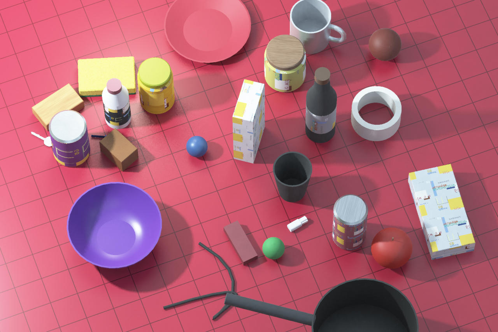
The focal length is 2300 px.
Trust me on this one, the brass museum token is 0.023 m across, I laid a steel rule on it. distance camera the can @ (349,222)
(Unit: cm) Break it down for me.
Real size ≈ 6.5 cm
Opposite edges: (332, 221), (366, 223)
Size in the image = √((366 - 332)² + (223 - 221)²) = 34 px
Distance = focal length · real size / size in the image = 2300 · 6.5 / 34 = 439.7 cm
